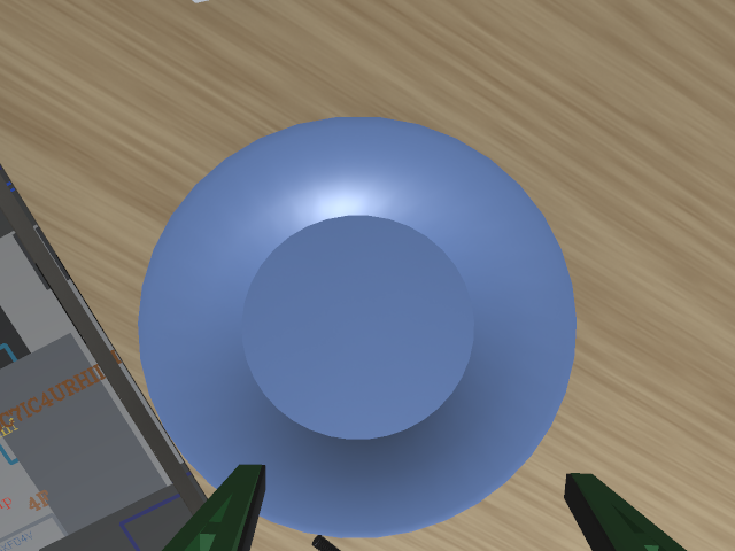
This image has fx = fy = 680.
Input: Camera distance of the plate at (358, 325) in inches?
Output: 9.1
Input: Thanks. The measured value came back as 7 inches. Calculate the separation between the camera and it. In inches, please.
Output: 7
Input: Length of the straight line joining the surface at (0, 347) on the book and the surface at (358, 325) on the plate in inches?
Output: 3.5
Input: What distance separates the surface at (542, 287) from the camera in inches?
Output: 6.7
